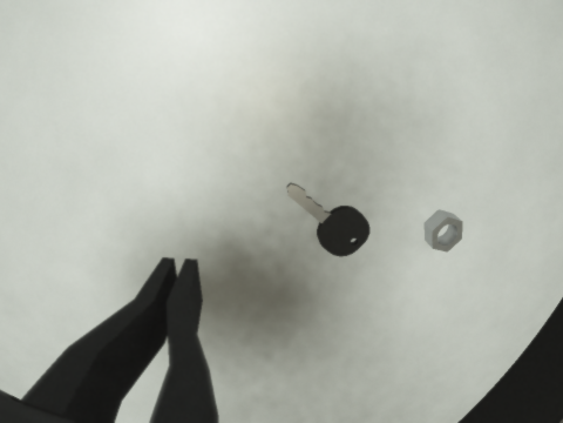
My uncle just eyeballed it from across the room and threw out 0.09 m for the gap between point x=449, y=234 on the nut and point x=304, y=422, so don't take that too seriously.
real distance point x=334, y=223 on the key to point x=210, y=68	0.09 m.
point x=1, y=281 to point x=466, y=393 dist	0.39 m.
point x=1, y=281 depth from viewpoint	0.17 m.
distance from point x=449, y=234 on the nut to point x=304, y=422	0.19 m.
